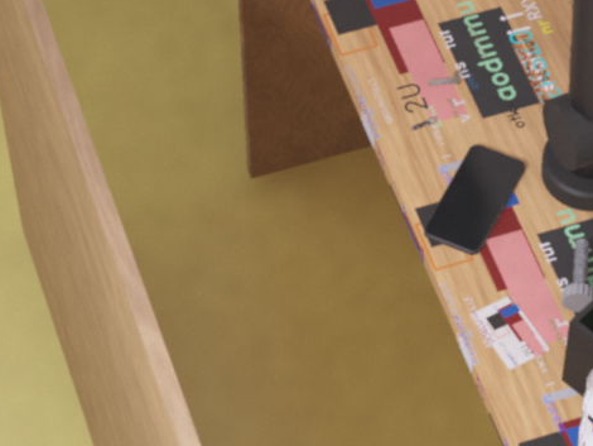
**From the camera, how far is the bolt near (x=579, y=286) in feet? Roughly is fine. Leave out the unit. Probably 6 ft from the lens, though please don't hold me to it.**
9

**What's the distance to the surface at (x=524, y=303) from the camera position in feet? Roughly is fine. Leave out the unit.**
9

